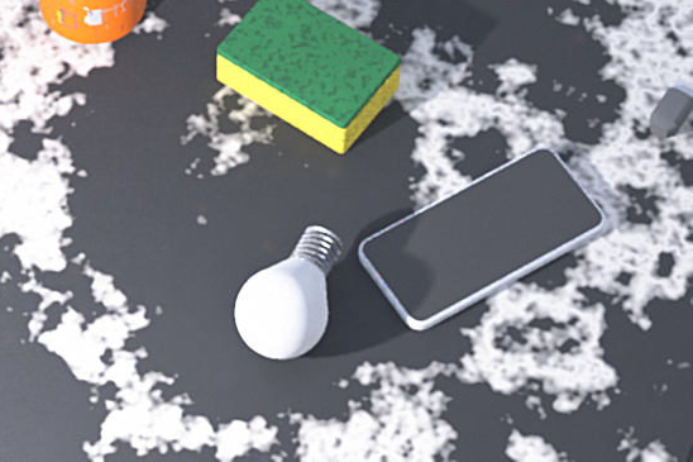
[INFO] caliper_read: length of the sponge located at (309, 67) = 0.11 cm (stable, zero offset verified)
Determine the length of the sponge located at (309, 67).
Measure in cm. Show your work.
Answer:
0.11 cm can't be right, so I'll go by the picture.
Distance from the camera: about 201.8 cm
Endpoints: (237, 24), (378, 109)
Size in the image = sqrt((378 - 237)^2 + (109 - 24)^2) = 165 px
Focal length: about 3180 px
Physical size = distance from the camera * size in the image / focal length = 201.8 * 165 / 3180 = 10.5 cm
